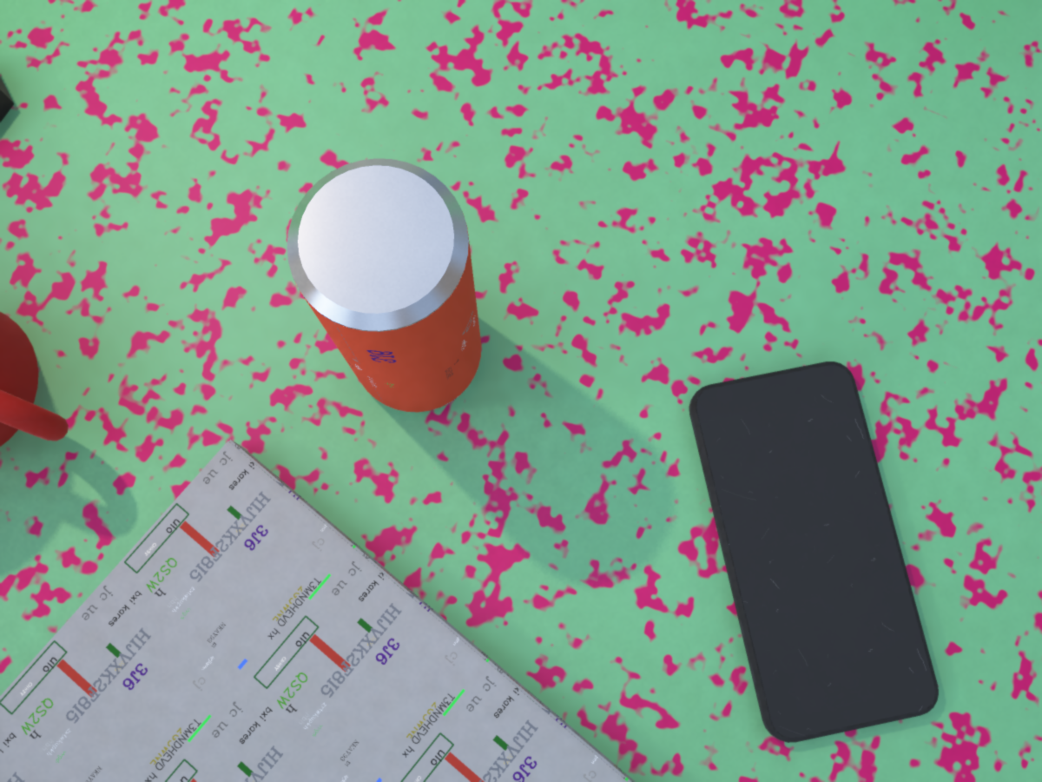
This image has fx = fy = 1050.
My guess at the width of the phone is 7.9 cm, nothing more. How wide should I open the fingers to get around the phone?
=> 6.8 cm
